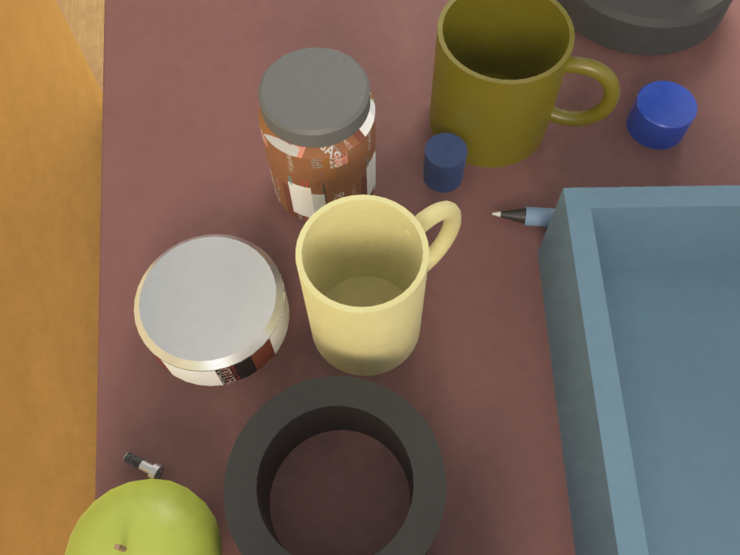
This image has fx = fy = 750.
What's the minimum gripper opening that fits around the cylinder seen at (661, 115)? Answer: 0.038 meters
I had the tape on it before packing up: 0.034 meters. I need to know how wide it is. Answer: 0.034 meters
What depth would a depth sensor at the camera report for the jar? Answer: 0.356 meters
